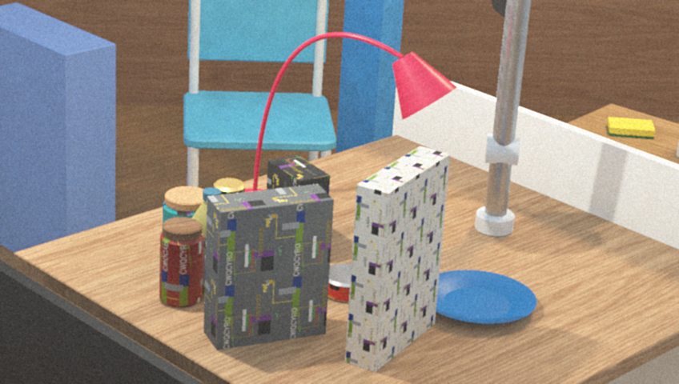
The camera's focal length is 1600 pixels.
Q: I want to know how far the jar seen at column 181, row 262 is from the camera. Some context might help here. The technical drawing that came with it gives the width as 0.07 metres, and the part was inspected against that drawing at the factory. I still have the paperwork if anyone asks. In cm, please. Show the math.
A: True size ~ 7.0 cm (given)
Endpoints: (159, 261), (202, 263)
Size in pixels = sqrt((202 - 159)**2 + (263 - 261)**2) = 43 px
Distance from the camera = focal length * true size / size in pixels = 1600 * 7.0 / 43 = 260.5 cm
